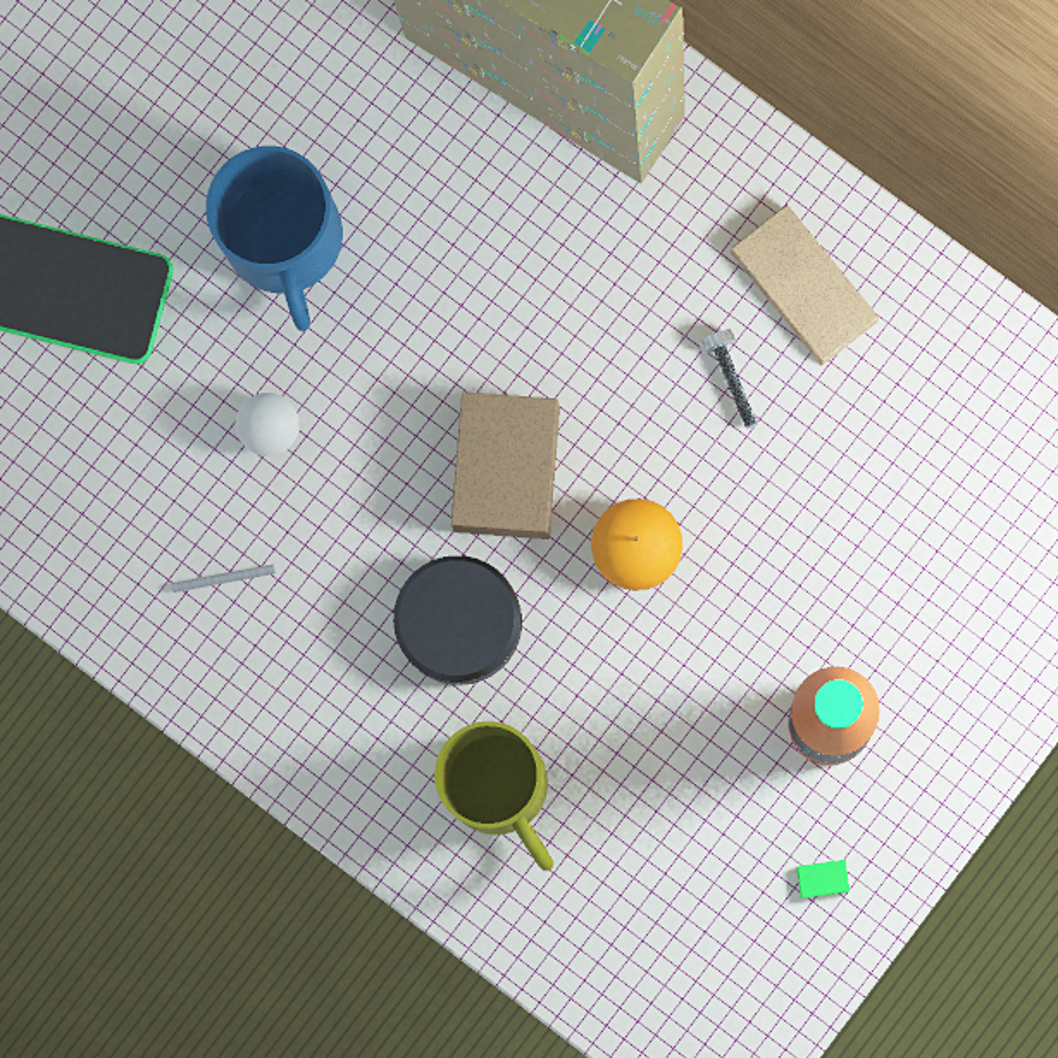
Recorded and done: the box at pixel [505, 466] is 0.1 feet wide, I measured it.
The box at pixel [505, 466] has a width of 0.1 feet.
